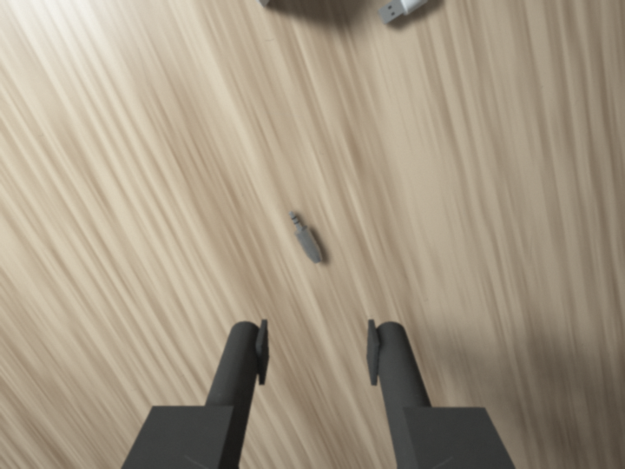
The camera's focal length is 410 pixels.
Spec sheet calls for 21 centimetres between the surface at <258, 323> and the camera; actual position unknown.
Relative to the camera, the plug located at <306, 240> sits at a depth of 26.1 centimetres.
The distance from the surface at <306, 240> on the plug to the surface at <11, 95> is 19.4 centimetres.
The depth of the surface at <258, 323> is 29.4 centimetres.
